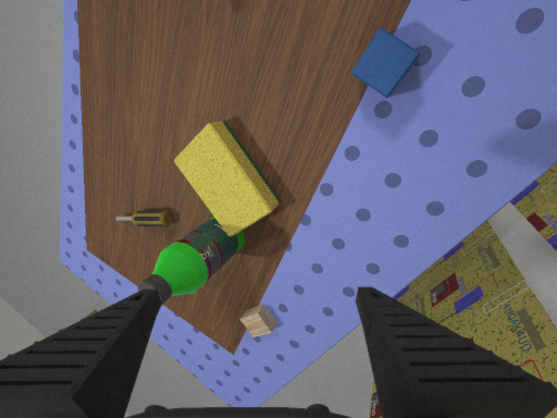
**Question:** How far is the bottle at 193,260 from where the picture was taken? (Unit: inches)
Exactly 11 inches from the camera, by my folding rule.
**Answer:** 11

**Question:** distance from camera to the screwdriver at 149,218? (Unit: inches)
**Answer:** 15.2

